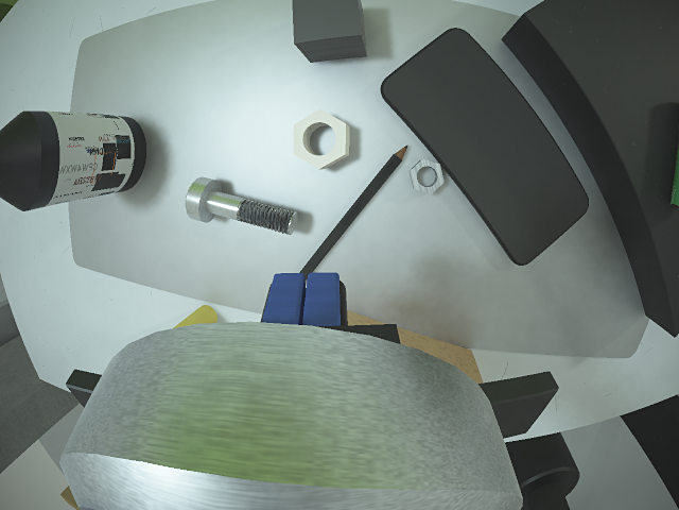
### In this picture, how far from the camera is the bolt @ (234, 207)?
19.8 cm

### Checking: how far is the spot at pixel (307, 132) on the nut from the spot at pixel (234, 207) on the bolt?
6.6 cm

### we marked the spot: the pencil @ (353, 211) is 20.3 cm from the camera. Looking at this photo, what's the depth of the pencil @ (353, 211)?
20.3 cm

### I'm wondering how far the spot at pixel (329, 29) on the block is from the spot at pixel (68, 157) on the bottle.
17.7 cm

